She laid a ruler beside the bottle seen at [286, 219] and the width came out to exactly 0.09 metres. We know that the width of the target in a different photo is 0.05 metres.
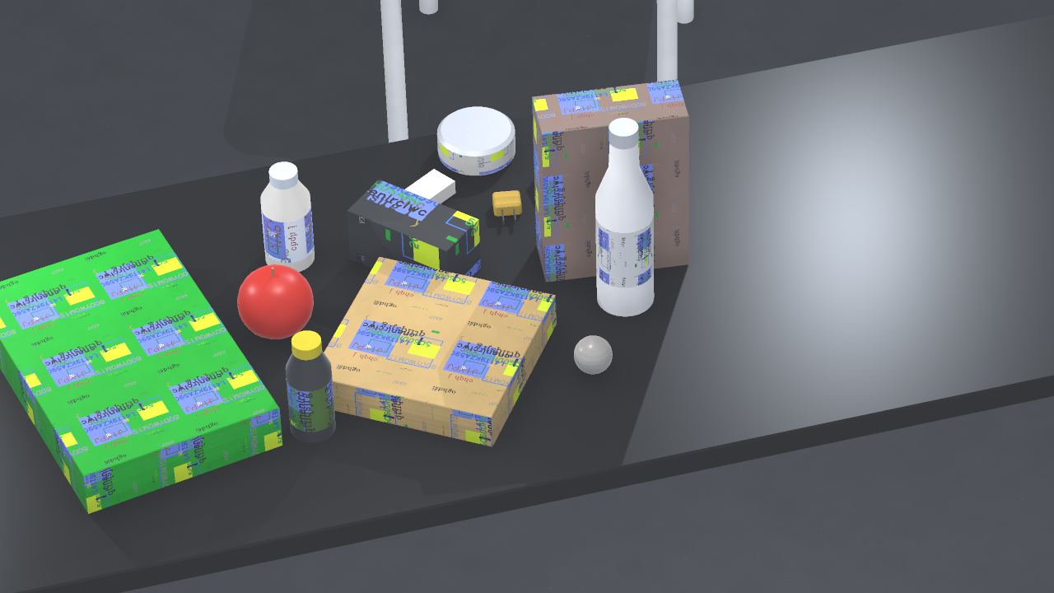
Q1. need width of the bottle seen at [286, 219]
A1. 0.09 metres

